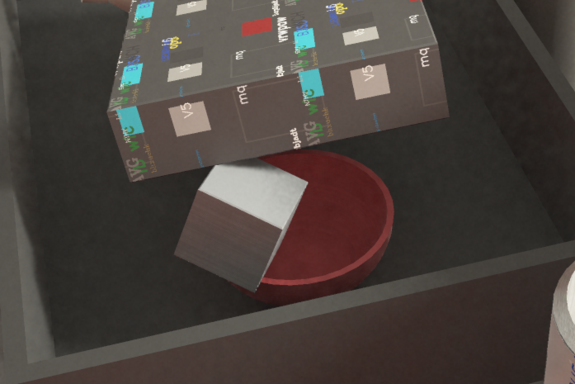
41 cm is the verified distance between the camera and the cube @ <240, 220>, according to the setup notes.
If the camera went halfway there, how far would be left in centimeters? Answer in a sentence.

That comes to 20.5 cm.

